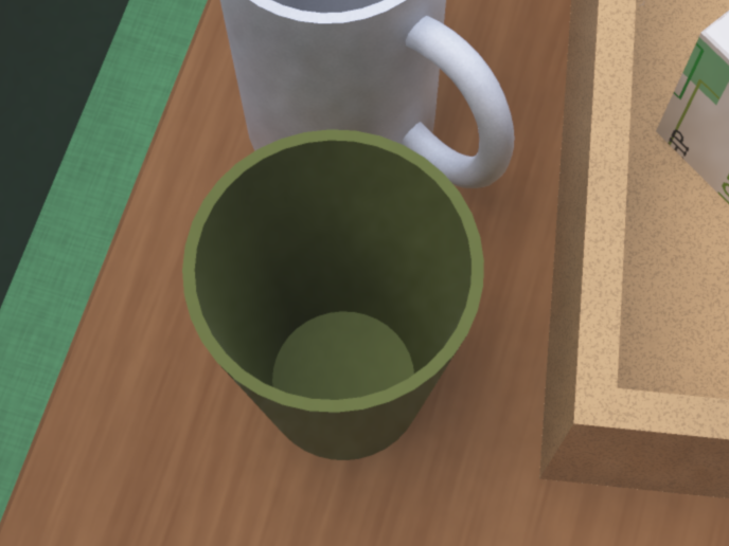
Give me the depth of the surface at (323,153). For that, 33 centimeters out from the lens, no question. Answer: 33 centimeters.
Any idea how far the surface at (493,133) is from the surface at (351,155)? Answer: 4.8 centimeters.
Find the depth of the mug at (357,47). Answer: 34.3 centimeters.
